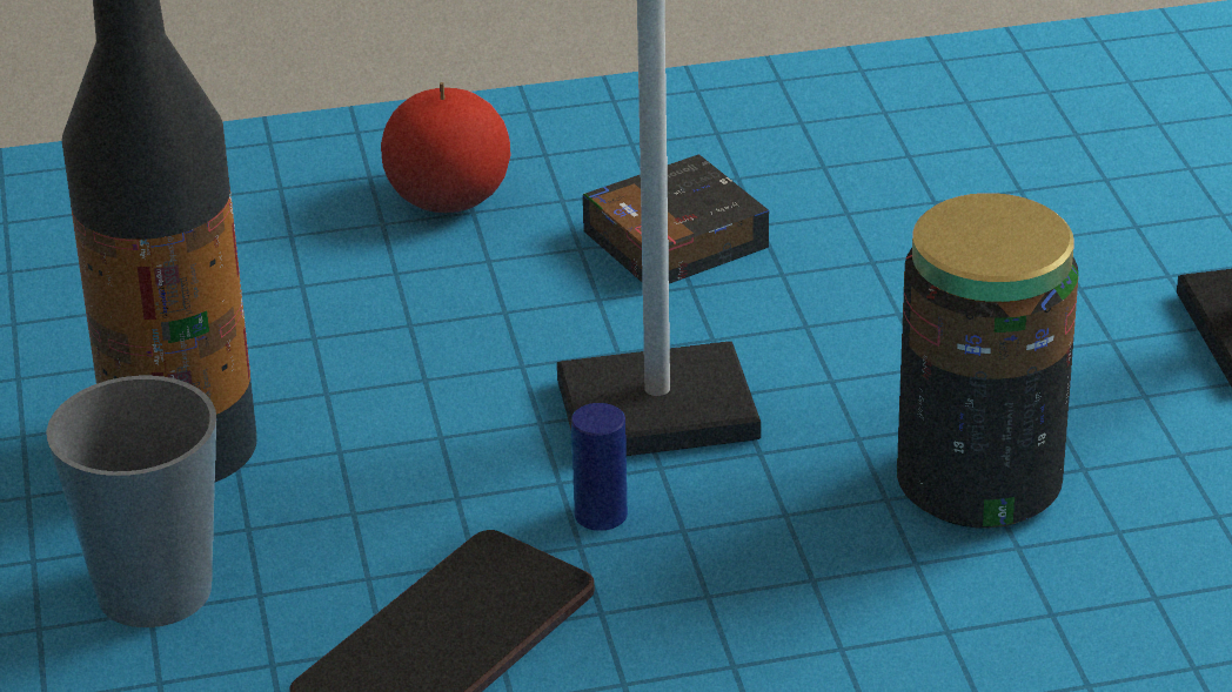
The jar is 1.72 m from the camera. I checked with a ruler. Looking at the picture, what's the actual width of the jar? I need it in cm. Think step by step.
Depth = 172.0 cm (given)
Endpoints: (902, 357), (1071, 363)
Span in pixels = sqrt((1071 - 902)^2 + (363 - 357)^2) = 169 px
Focal length: about 3040 px
Real span = depth * span in pixels / focal length = 172.0 * 169 / 3040 = 9.6 cm
